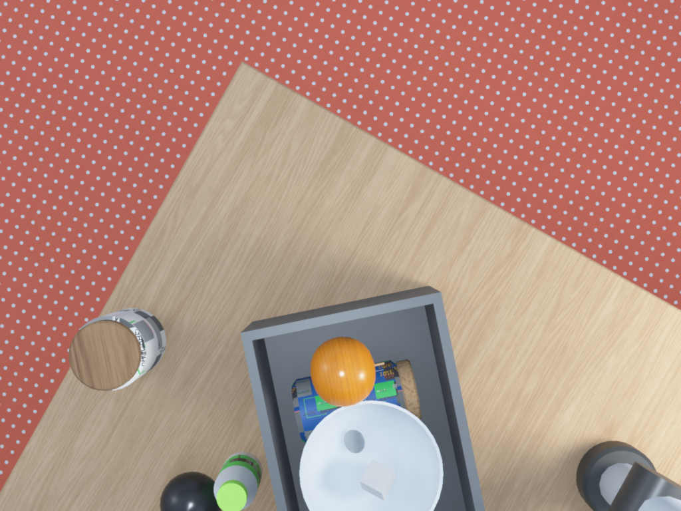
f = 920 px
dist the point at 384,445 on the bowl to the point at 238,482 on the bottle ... 15.4 centimeters
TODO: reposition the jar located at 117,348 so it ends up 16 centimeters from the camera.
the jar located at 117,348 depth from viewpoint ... 88.4 centimeters
